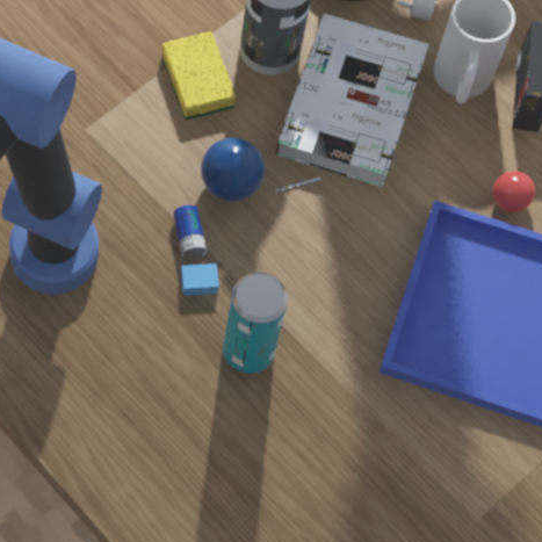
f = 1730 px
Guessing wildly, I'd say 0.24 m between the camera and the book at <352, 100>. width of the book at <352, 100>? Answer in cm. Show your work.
Distance from the camera ≈ 185.2 cm
Opposite edges: (299, 82), (404, 116)
Size in the image = √((404 − 299)² + (116 − 82)²) = 110 px
True size = distance from the camera × size in the image / focal length = 185.2 × 110 / 1730 = 11.8 cm
